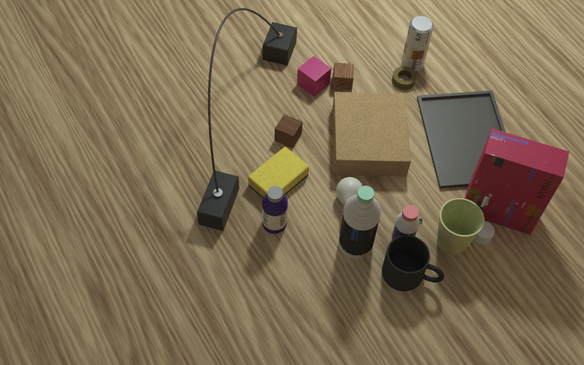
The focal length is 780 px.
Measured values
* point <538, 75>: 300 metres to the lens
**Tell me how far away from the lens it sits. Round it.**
It looks closer to 1.8 metres, so I'd double-check that 300 metres.

